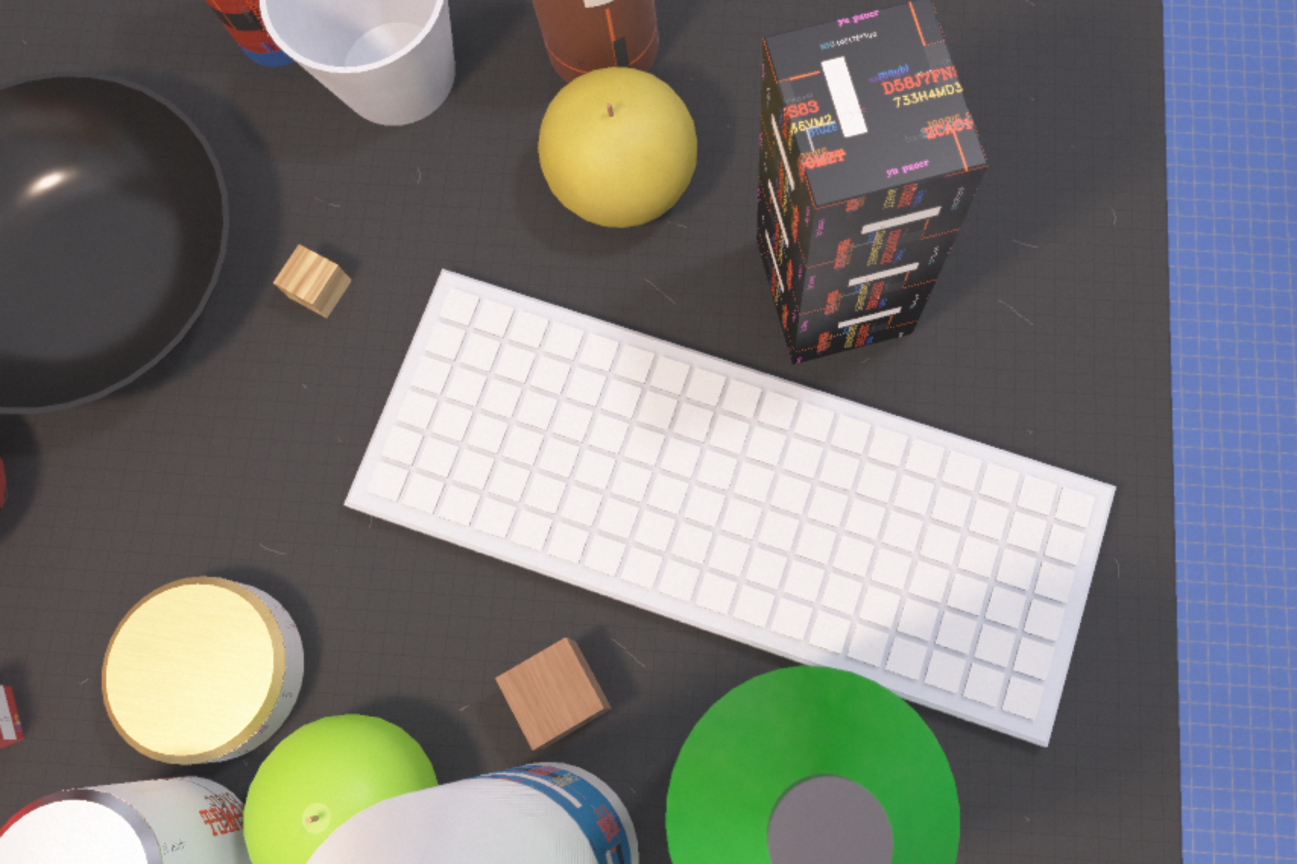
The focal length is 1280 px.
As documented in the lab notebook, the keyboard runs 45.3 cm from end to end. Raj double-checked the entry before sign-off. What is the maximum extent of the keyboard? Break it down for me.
True size = 45.3 cm (your figure)
No estimate is needed, so the answer is 45.3 cm.
